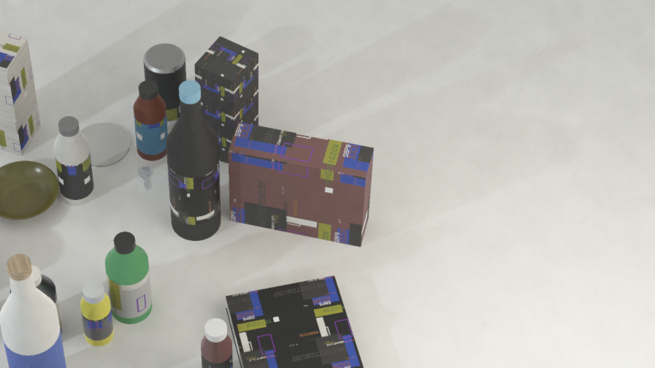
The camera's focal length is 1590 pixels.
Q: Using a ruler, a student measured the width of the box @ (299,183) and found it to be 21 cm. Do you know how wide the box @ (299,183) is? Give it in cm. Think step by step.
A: True size ≈ 21.0 cm, as given
There's nothing to calculate: the width is 21.0 cm.
